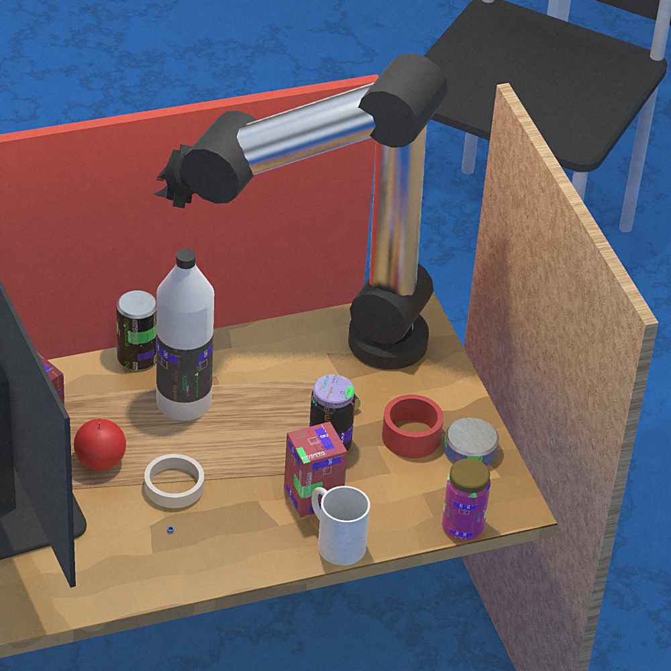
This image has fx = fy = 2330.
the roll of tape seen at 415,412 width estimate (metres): 0.09
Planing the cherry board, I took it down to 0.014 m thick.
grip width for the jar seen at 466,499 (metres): 0.06
